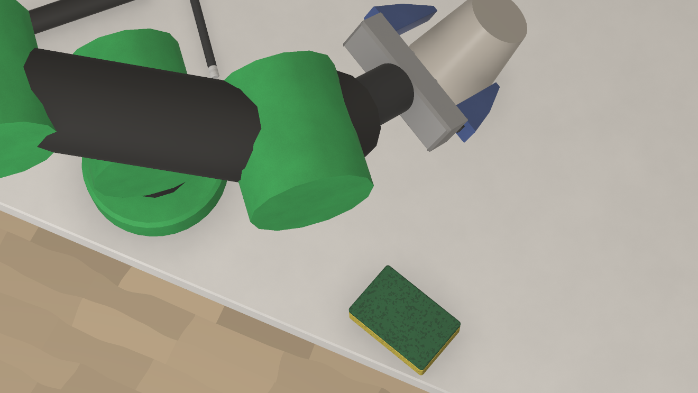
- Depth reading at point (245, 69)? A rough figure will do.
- 4 feet
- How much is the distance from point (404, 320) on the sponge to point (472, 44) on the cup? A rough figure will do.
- 1 foot
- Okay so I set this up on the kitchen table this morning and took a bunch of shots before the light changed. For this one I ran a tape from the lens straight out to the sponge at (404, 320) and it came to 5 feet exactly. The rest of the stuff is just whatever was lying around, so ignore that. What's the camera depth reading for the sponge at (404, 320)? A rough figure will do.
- 5 feet
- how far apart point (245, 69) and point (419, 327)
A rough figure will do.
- 1 foot
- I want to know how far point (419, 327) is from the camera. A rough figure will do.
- 5 feet
